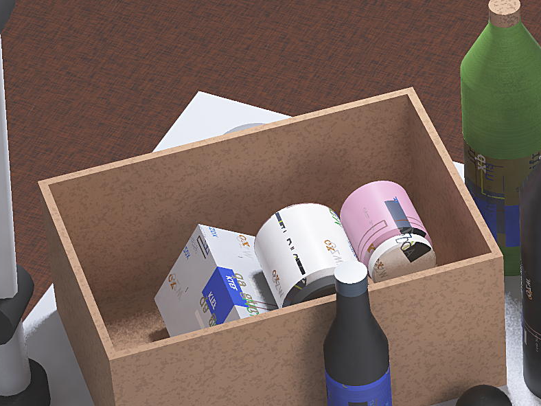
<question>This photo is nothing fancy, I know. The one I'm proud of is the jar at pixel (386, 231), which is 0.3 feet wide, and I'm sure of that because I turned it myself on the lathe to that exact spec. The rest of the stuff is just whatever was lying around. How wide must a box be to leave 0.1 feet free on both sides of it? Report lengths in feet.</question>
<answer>0.5 feet</answer>
